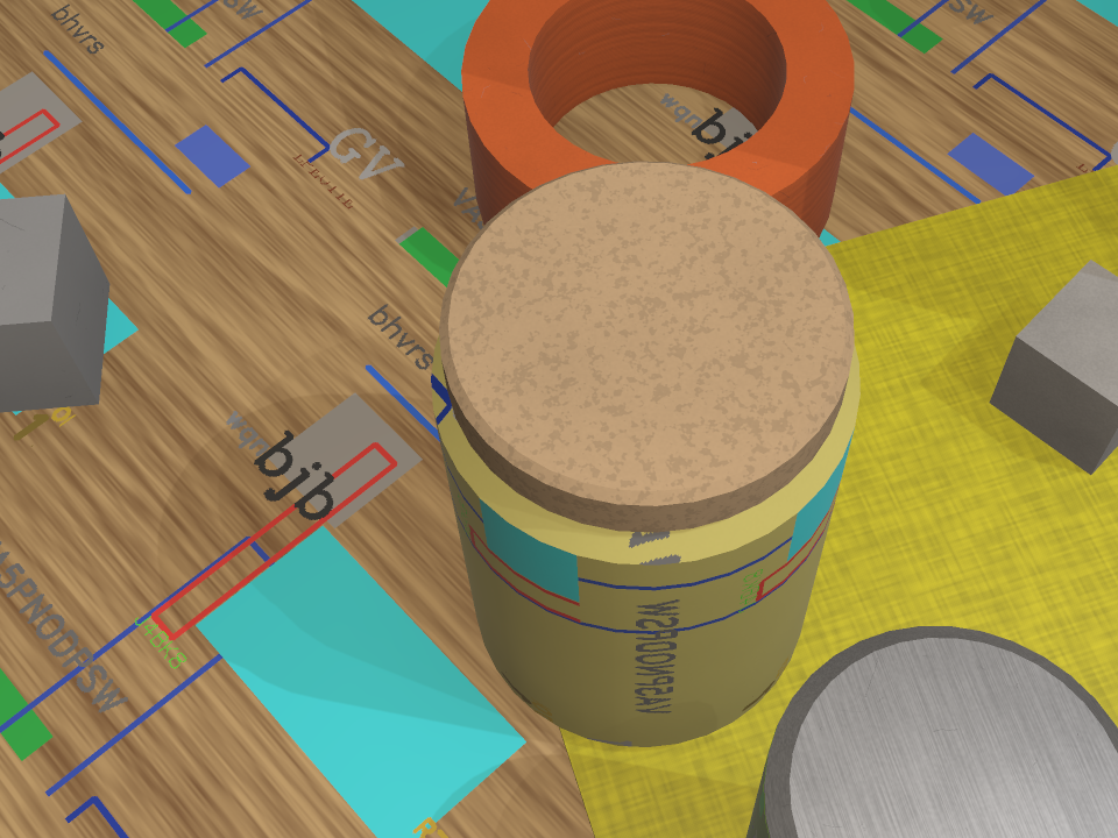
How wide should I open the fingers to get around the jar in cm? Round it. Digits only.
8
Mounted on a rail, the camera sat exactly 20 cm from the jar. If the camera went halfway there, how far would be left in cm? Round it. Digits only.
10
